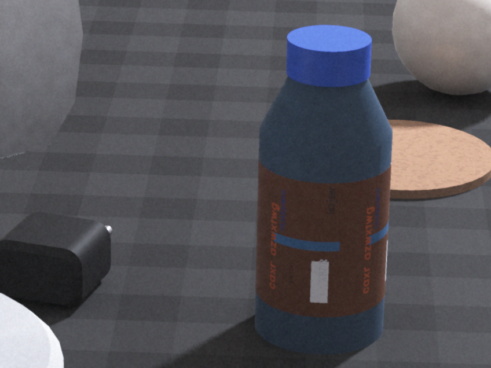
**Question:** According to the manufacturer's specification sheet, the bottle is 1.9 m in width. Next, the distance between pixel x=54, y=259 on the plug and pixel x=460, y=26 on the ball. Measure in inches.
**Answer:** ~11.1 inches

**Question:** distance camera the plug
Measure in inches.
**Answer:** Somewhere near 30.5 inches.

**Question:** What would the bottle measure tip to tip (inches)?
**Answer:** Estimated 4.7 inches.

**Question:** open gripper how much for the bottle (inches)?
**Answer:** About 1.9 inches, going by the photo. Is 1.9 m a typo?

